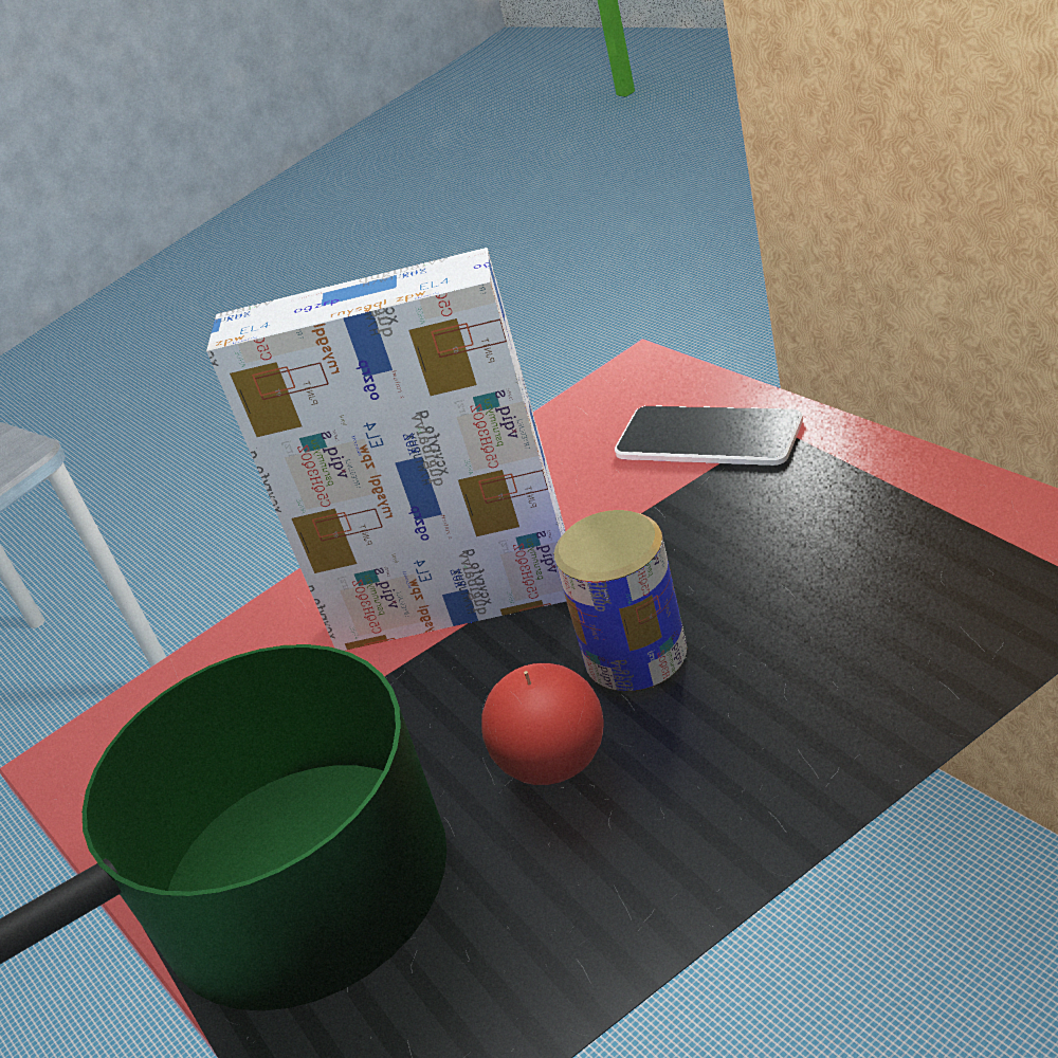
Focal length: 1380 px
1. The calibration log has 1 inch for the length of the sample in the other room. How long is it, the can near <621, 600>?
5 inches
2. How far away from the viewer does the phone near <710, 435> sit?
46.2 inches
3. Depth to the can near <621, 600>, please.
35.8 inches
